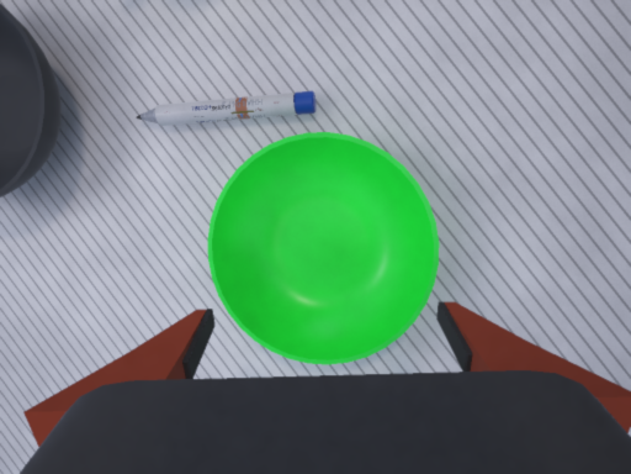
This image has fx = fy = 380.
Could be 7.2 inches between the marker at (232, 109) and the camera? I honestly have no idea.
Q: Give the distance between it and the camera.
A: 10.1 inches.
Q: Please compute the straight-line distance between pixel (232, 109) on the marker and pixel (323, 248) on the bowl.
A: 4.5 inches.
